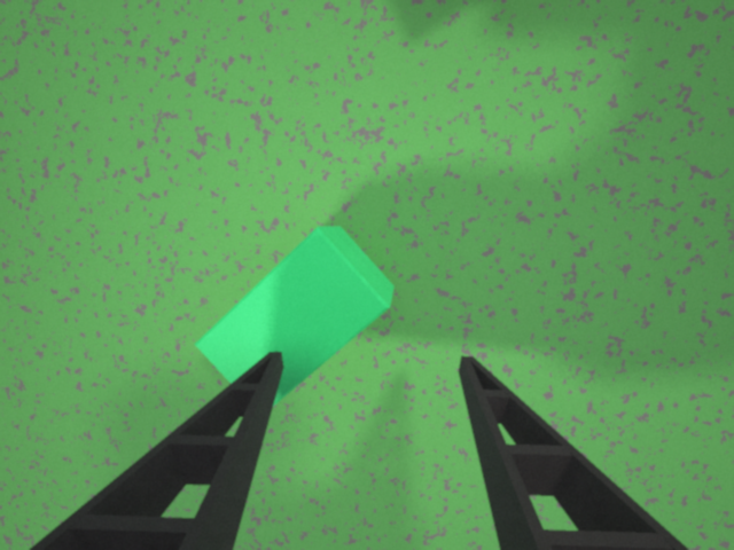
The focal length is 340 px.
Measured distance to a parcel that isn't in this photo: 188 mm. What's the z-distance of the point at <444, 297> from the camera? 150 mm
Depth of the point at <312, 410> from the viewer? 165 mm
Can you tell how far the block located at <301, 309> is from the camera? 115 mm
